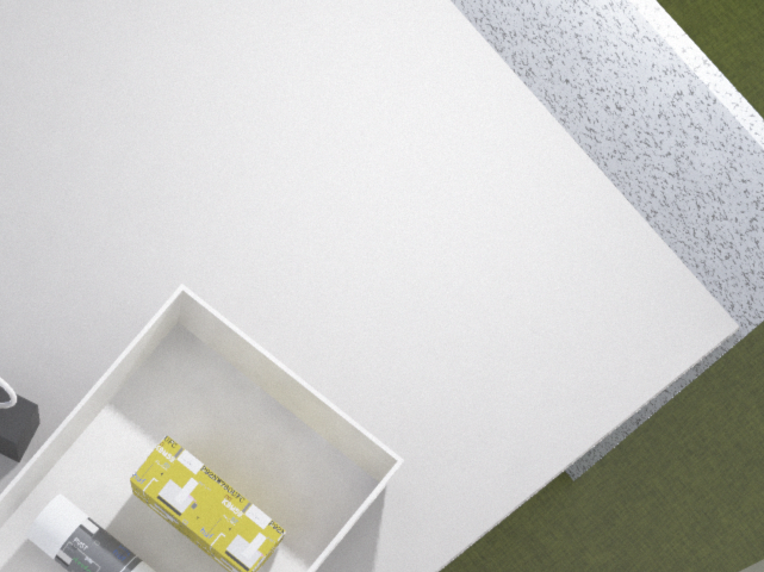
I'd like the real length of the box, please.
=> Approximately 0.16 metres.
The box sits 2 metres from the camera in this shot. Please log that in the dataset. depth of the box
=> Based on your figure, 2 metres.
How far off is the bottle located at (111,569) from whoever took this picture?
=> 2.03 metres.
